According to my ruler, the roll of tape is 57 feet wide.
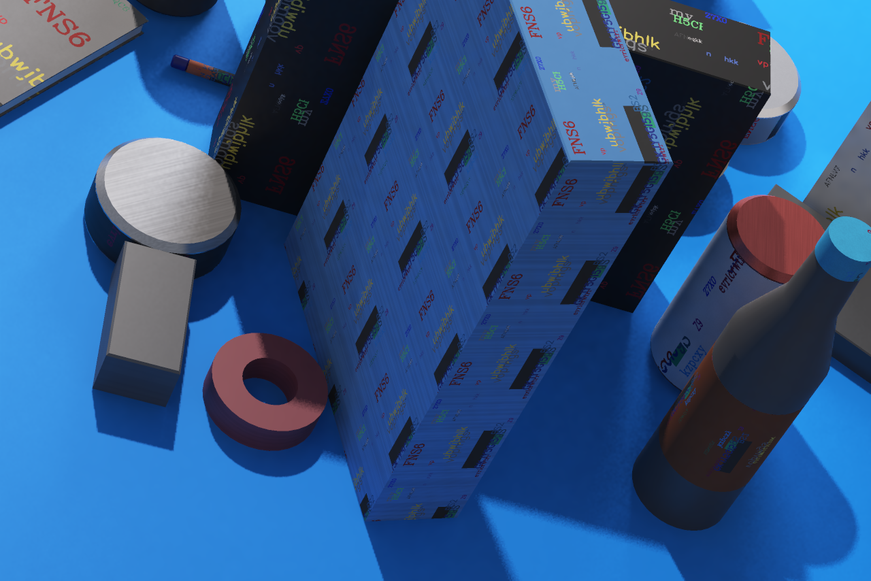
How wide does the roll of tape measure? Roughly 0.2 feet. The 57 feet figure must have the wrong number or unit.
